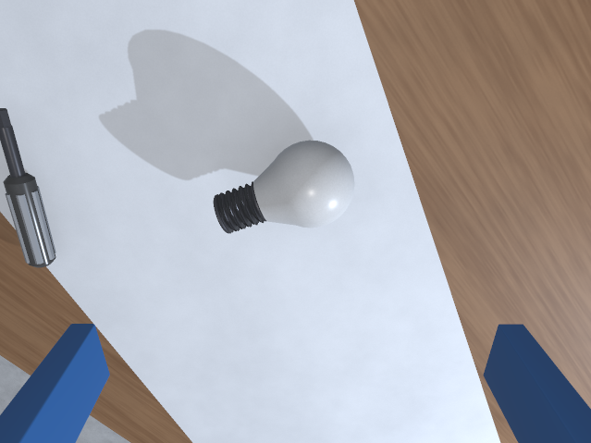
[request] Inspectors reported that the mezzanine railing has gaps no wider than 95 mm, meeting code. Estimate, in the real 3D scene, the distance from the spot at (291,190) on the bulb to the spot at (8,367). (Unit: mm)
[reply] Around 1535 mm
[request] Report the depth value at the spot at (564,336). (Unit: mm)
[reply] Around 325 mm
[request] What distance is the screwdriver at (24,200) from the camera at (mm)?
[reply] Around 248 mm
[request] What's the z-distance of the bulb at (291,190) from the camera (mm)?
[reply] Around 216 mm
